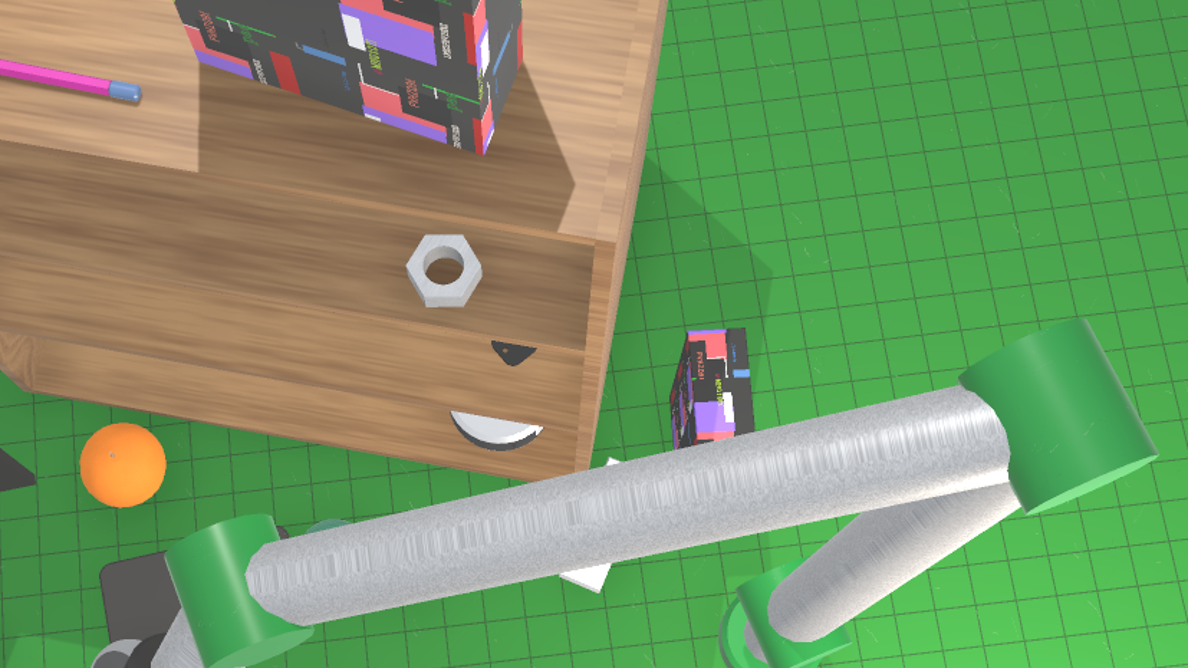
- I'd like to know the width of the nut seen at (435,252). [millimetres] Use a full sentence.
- The width of the nut seen at (435,252) is 43 millimeters.
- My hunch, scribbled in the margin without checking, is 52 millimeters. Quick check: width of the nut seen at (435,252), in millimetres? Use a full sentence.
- For the nut seen at (435,252), the width is 43 millimeters.
